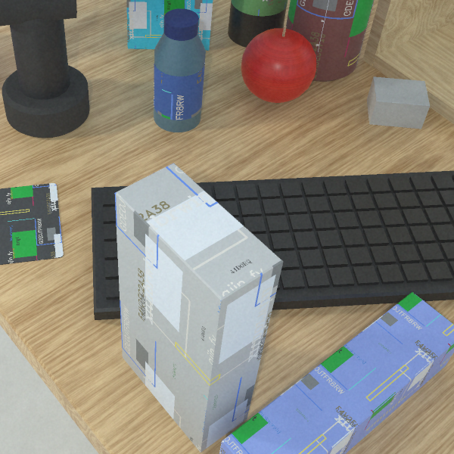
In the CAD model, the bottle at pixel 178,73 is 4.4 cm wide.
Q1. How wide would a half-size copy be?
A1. 2.2 cm

